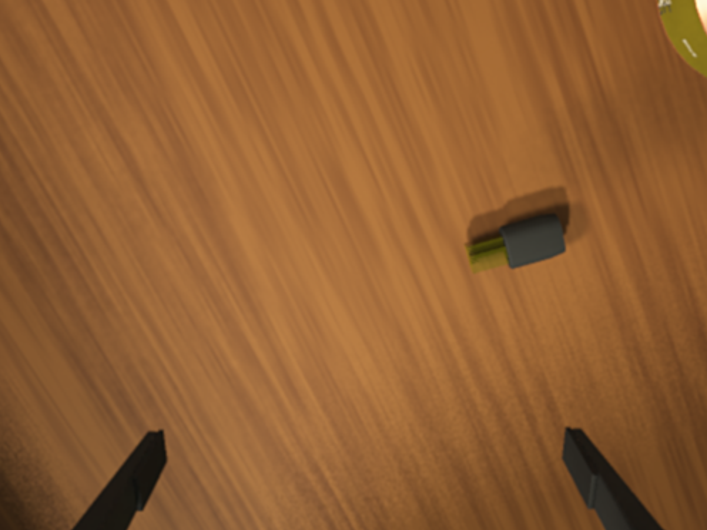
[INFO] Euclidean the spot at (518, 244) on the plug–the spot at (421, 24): 9 cm
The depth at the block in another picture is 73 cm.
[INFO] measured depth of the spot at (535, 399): 27 cm
